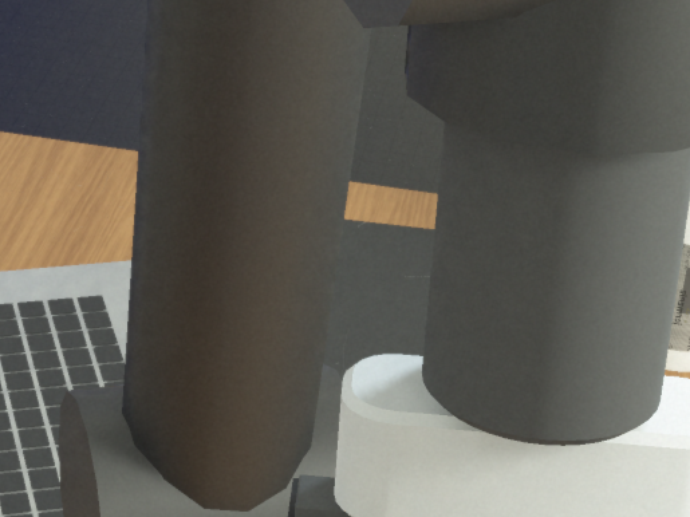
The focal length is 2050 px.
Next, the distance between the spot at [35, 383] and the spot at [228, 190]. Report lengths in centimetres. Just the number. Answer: 54.2
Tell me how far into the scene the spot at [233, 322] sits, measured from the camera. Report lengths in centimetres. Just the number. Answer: 72.8
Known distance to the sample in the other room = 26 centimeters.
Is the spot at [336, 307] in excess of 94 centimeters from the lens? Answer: yes
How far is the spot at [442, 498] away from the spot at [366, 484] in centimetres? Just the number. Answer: 1.8
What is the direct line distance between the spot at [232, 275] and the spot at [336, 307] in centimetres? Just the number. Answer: 61.1
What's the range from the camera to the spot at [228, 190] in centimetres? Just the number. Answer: 69.2
